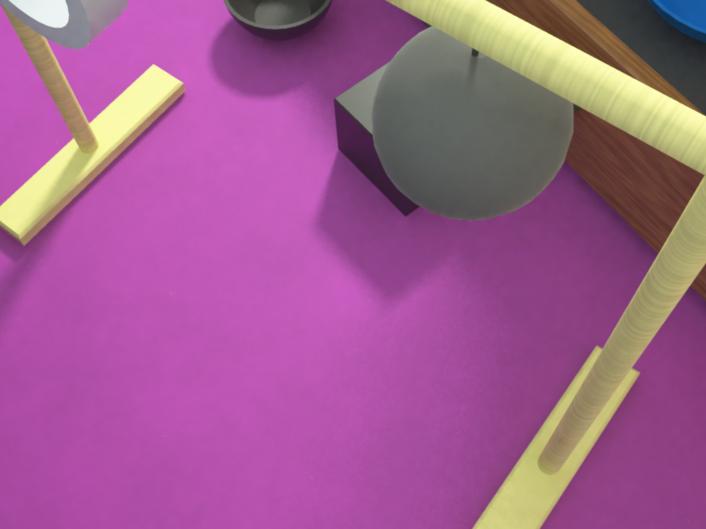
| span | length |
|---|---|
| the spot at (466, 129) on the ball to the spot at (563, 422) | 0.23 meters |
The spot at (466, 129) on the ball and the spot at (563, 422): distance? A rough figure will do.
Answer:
0.23 meters.
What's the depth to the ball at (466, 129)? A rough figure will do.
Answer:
0.28 meters.
